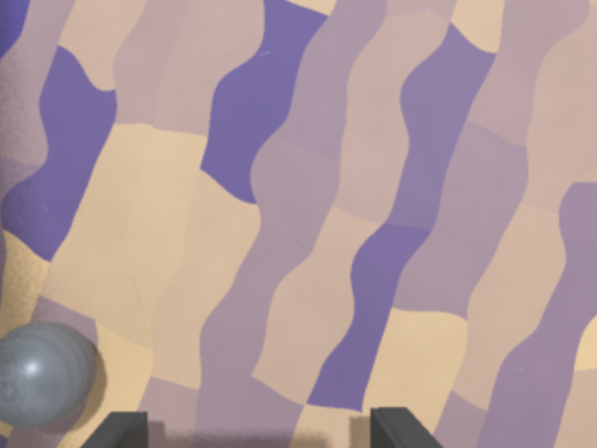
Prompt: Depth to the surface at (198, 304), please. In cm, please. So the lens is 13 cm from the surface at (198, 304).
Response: 13 cm.

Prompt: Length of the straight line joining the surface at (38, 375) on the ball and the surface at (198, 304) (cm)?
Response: About 4.9 cm.

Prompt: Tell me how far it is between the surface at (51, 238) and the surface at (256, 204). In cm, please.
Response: About 6.9 cm.

